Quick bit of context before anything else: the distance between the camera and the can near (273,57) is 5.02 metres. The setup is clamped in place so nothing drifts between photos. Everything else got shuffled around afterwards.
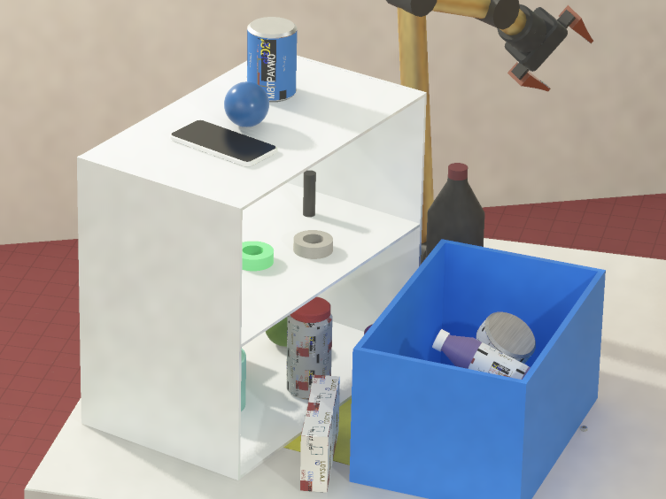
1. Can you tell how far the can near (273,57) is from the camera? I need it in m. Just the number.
5.02
